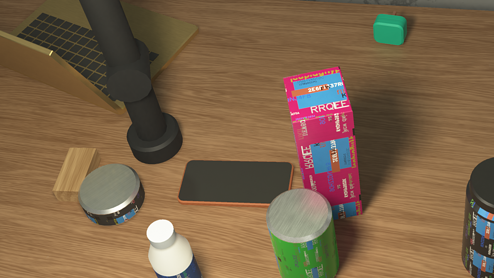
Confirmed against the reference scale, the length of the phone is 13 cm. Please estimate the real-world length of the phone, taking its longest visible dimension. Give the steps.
Real size = 13.0 cm (given)
Answer: 13.0 cm
